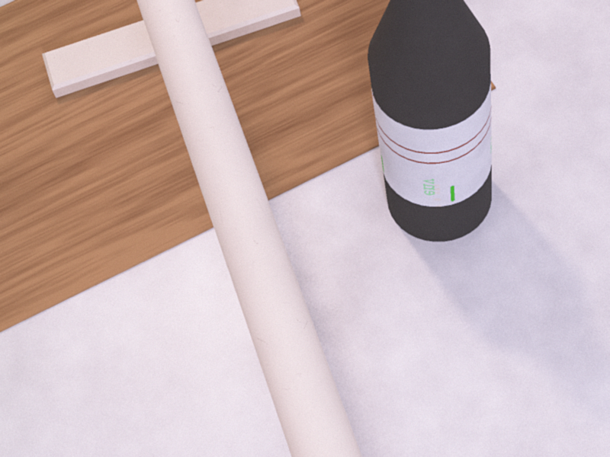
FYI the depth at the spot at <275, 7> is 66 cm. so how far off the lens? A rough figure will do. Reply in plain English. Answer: The camera is separated from the spot at <275, 7> by 66 cm.
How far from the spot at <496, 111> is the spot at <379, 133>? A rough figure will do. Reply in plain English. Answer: The direct distance between the spot at <379, 133> and the spot at <496, 111> works out to 9 cm.
